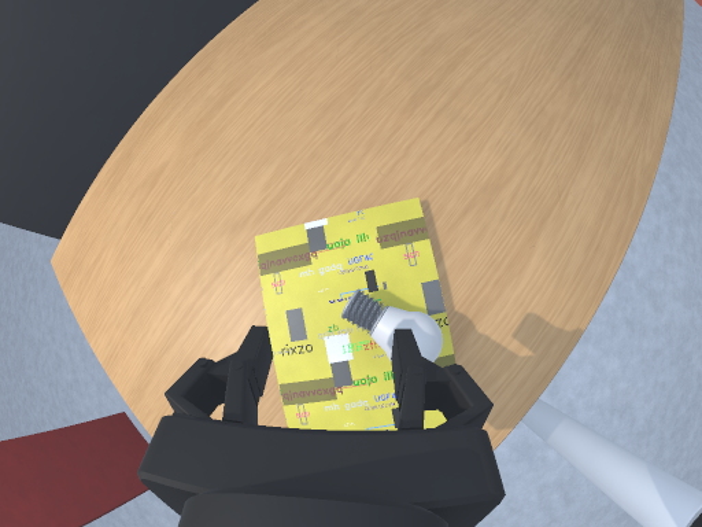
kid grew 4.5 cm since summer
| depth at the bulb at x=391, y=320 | 21.6 cm |
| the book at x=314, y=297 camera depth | 26.3 cm |
